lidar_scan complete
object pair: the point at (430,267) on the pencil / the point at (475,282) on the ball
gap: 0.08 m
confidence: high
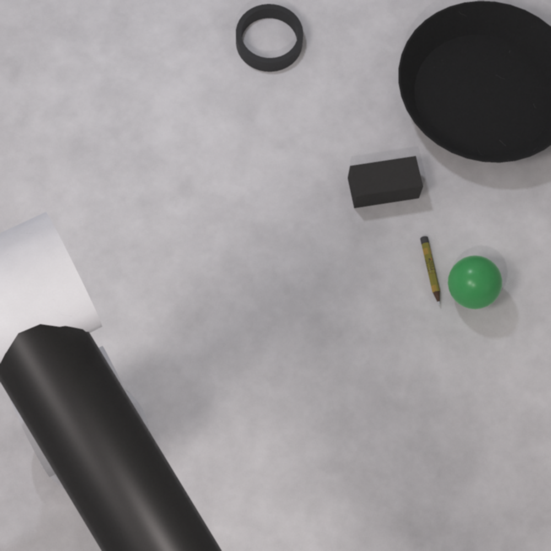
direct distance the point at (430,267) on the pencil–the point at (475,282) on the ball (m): 0.08
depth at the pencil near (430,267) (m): 1.47
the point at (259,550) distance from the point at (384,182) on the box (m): 0.48
